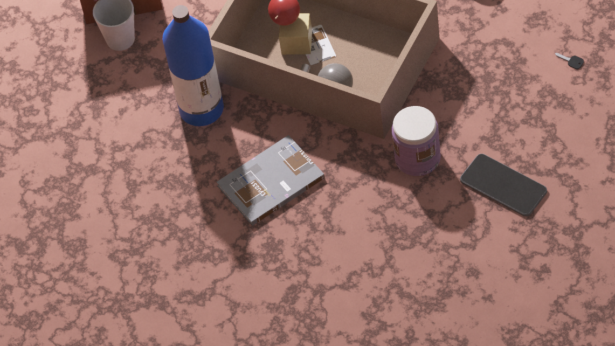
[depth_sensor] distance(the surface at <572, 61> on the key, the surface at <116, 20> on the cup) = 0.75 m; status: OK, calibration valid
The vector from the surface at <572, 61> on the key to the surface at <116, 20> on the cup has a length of 0.75 m.
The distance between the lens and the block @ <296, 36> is 4.04 m.
